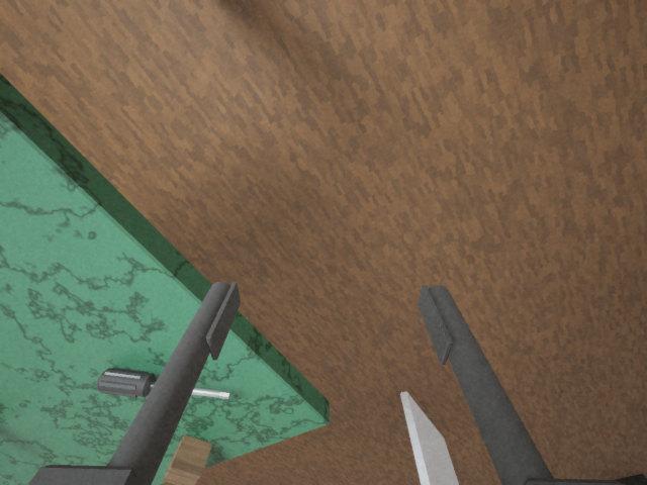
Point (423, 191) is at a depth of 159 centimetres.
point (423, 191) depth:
159 centimetres
